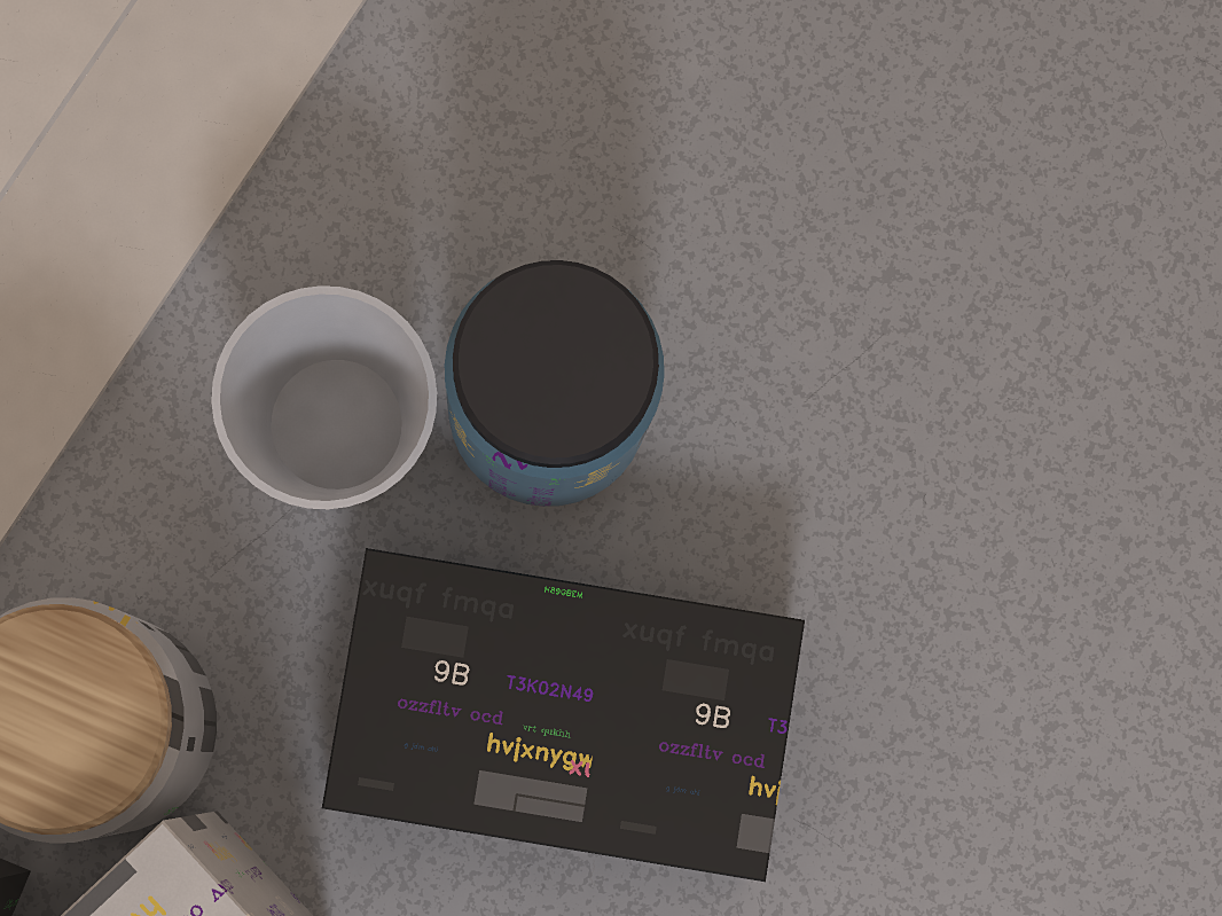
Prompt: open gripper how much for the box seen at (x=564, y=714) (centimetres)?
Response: 9.5 centimeters

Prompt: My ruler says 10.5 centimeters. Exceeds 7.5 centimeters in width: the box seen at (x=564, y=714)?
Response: yes

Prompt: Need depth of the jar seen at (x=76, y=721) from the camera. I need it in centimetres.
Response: 98.8 centimeters

